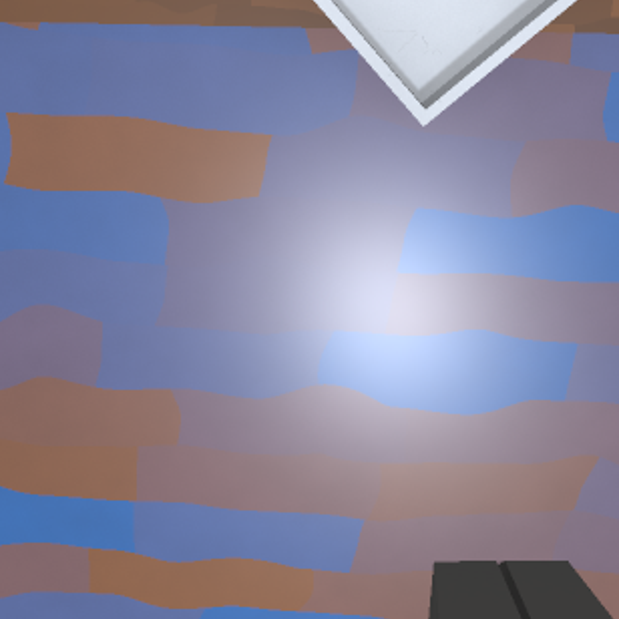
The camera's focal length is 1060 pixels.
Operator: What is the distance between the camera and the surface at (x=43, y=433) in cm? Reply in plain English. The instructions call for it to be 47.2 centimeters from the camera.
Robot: Roughly 44.3 centimeters from the viewpoint.
